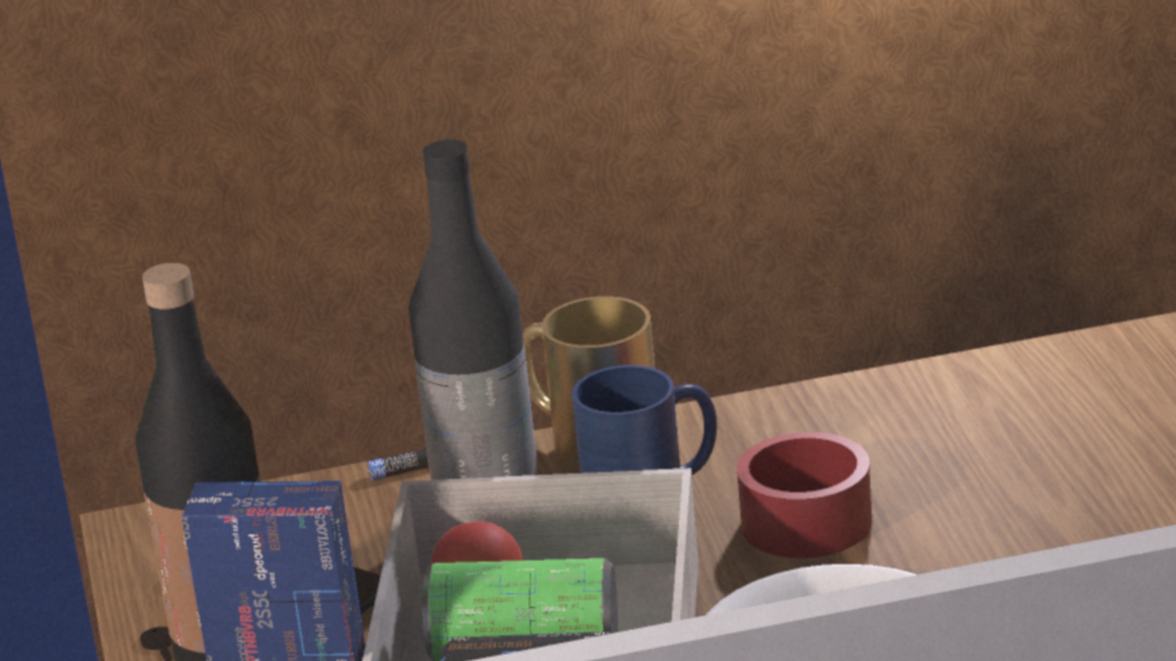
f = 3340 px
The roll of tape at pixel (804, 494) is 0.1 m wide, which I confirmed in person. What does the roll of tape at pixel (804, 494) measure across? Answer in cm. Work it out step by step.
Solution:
Actual size ≈ 10.0 cm, as given
Answer: 10.0 cm
